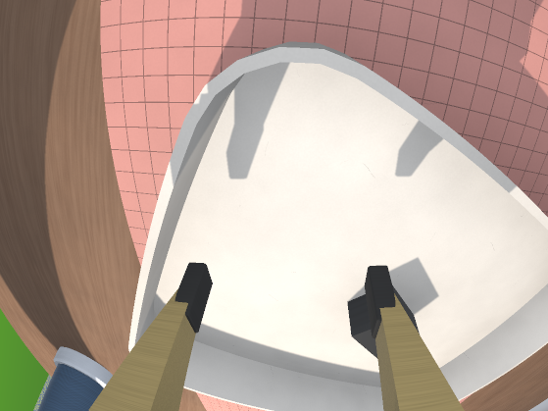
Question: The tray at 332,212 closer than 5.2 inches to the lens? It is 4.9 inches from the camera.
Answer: Yes.

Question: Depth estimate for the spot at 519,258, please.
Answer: 5.1 inches.

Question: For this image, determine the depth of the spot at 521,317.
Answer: 6 inches.

